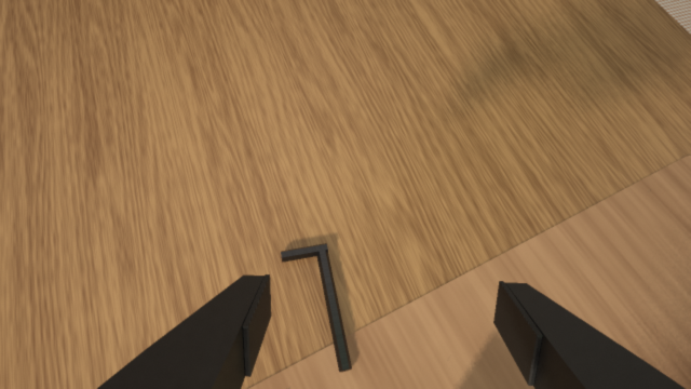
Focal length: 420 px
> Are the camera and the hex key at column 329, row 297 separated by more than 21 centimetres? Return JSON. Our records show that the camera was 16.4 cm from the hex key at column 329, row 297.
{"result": false}
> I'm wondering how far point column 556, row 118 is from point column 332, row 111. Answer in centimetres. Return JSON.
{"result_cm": 11.9}
